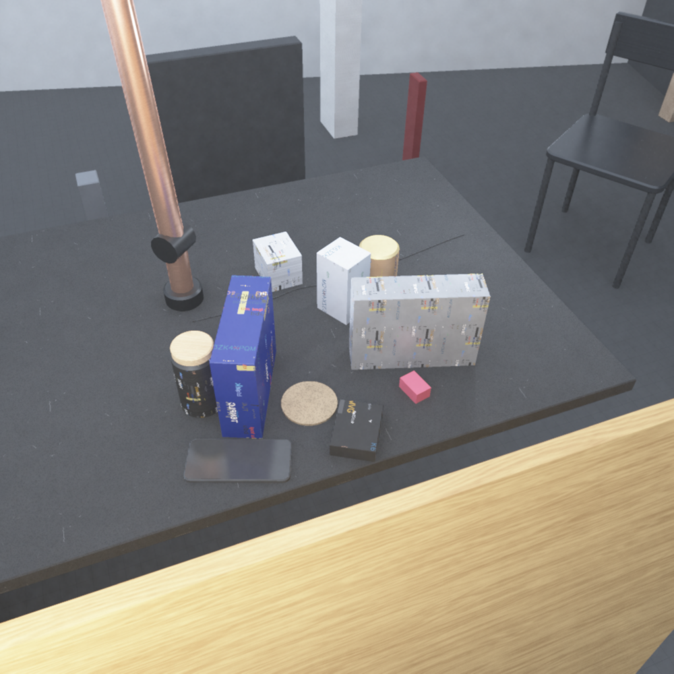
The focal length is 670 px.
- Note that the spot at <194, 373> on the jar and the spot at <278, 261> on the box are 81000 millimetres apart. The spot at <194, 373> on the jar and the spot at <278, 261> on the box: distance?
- About 344 millimetres, going by the photo. Is 81000 millimetres a typo?
